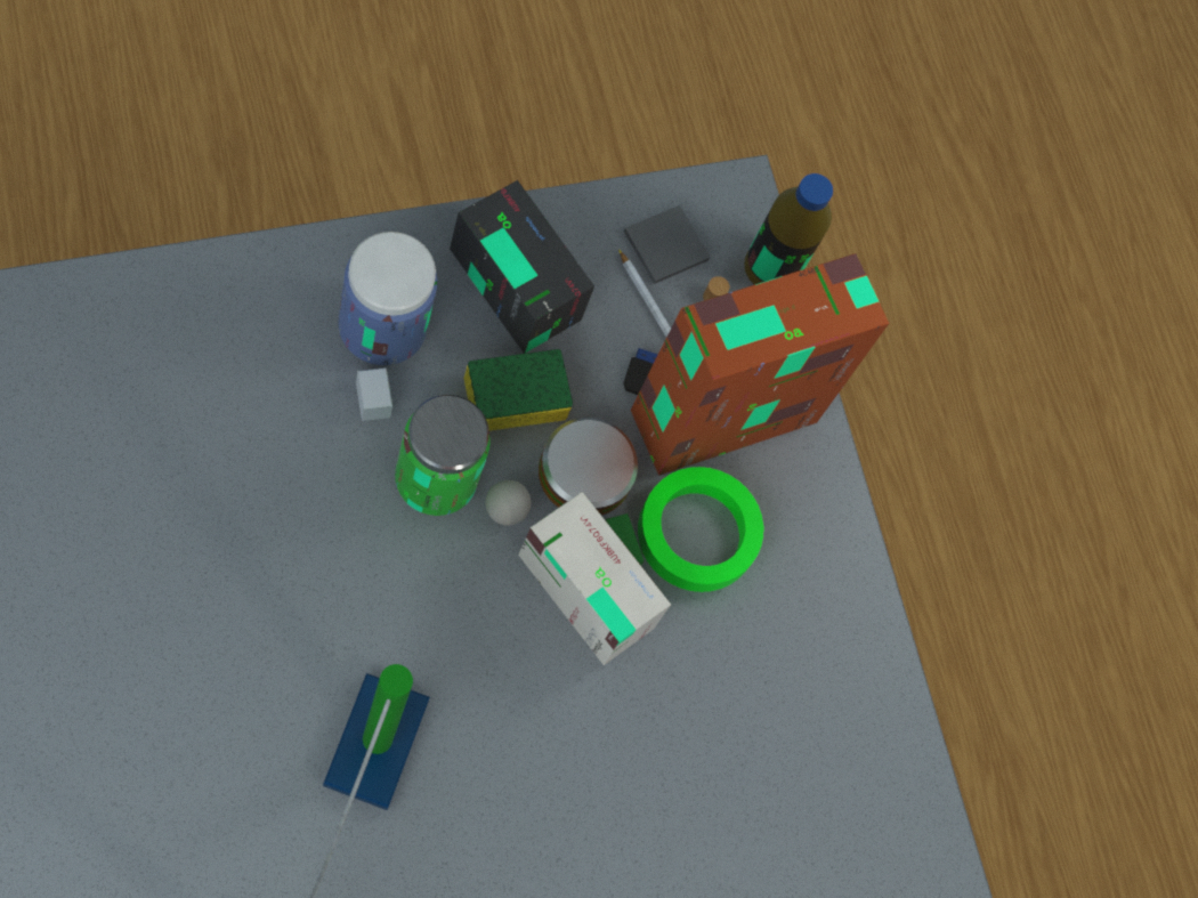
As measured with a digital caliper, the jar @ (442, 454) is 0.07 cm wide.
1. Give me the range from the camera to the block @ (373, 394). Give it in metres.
Estimated at 1.86 metres.
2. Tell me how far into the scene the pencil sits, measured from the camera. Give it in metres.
About 1.95 metres.
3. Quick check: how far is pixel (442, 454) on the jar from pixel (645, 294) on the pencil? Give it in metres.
Just about 0.31 metres.
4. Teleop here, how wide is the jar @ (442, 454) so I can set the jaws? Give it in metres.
It looks closer to 0.07 metres, so I'd double-check that 0.07 cm.
